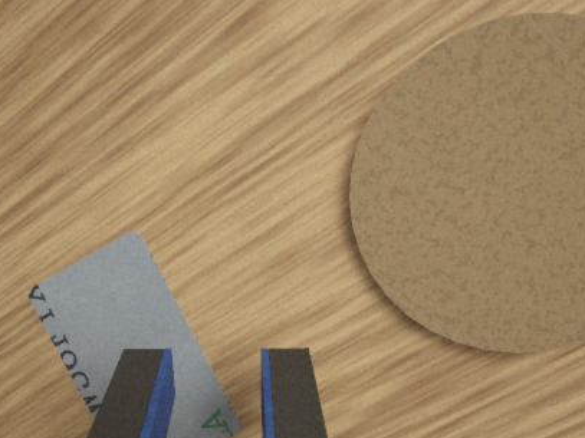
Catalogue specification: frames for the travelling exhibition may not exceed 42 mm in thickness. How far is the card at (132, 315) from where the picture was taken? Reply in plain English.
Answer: Maybe 172 mm.
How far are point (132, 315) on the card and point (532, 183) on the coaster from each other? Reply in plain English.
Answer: Estimated: 142 mm.
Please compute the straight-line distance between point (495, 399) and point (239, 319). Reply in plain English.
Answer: Somewhere around 91 mm.
